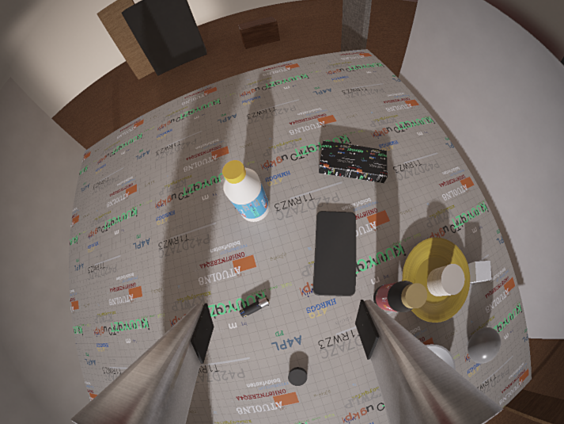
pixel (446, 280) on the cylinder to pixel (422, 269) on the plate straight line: 5.9 centimeters
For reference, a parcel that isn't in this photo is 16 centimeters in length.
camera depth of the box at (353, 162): 39.5 centimeters
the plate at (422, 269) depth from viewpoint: 33 centimeters
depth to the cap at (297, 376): 28.5 centimeters
